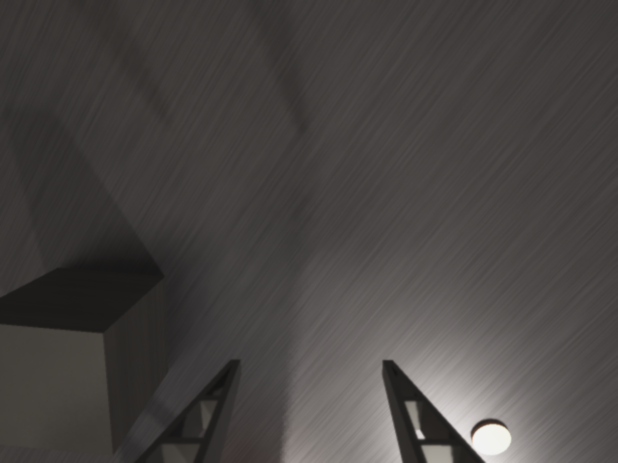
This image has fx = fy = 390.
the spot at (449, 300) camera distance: 189 mm
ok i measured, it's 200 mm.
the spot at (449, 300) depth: 200 mm
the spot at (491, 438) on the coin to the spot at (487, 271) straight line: 100 mm
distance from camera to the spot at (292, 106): 179 mm
